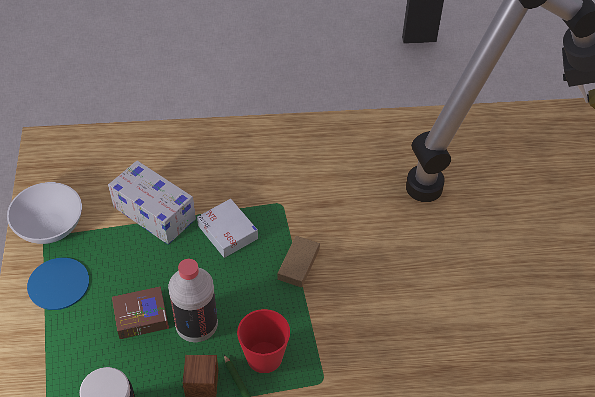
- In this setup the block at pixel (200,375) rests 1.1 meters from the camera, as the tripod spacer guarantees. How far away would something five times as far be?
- That would be 5.5 meters.
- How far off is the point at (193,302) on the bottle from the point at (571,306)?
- Straight line: 0.53 meters.
